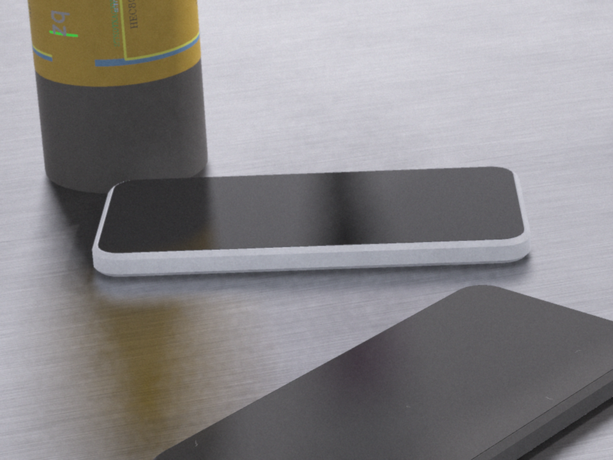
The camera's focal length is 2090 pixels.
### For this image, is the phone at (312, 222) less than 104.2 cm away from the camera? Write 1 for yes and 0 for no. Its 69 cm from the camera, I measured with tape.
1

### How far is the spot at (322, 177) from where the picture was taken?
Approx. 72.7 cm

